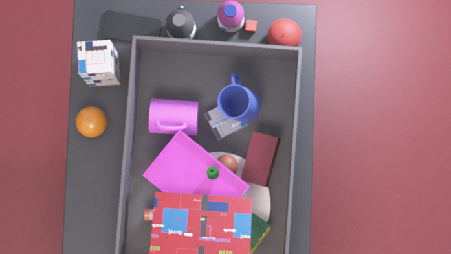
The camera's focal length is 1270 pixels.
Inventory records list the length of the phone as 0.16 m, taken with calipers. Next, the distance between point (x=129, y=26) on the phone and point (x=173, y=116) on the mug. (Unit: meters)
0.31
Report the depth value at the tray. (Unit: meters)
3.4
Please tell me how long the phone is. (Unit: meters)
0.16
